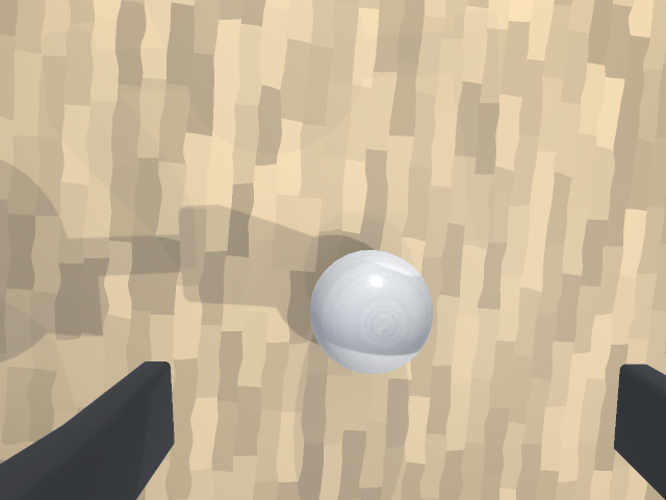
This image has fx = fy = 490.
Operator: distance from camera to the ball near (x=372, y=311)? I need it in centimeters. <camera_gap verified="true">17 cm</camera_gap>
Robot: 17 cm
